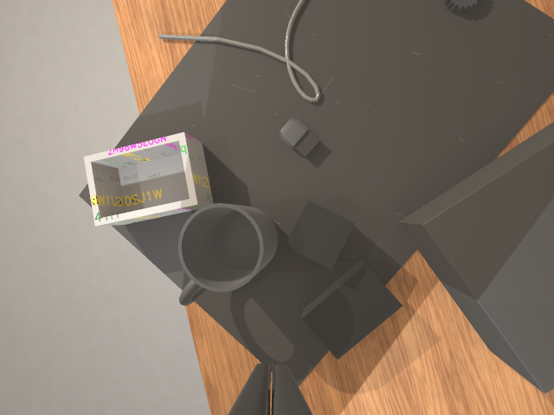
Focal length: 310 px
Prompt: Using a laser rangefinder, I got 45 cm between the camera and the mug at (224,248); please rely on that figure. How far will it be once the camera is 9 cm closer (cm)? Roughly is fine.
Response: 36 cm

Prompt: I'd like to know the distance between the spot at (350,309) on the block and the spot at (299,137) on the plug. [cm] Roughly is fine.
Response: ~24 cm

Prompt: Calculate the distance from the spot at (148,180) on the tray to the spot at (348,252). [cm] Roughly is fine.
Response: ~32 cm

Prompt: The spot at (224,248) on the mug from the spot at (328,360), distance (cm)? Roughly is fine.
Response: ~22 cm

